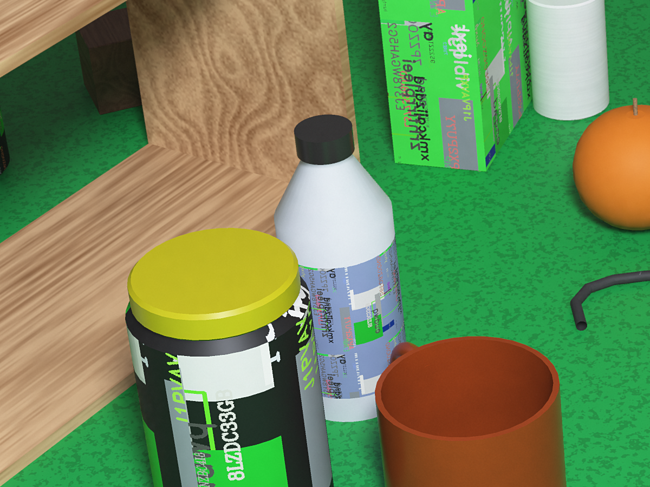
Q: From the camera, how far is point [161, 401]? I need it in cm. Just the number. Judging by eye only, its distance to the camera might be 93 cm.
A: 118
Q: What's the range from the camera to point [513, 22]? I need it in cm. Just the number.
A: 155
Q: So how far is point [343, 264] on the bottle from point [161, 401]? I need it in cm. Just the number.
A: 14
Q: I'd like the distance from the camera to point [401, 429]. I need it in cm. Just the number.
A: 117
